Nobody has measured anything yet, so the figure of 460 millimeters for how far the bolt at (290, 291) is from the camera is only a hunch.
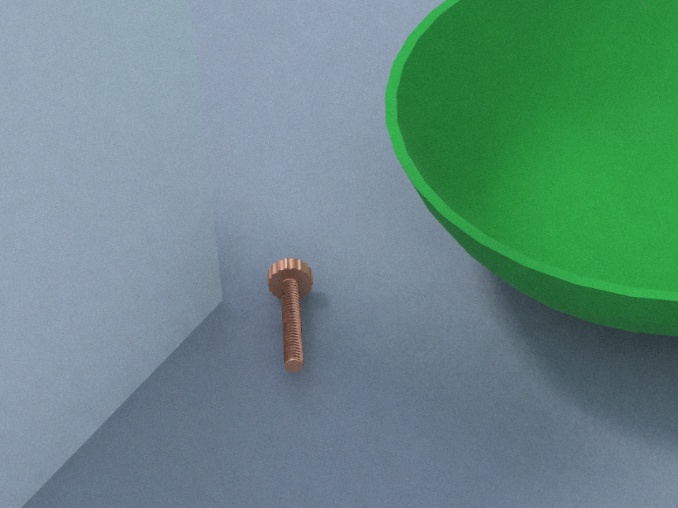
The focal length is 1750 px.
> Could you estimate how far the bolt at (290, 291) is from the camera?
454 millimeters.
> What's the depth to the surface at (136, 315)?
429 millimeters.
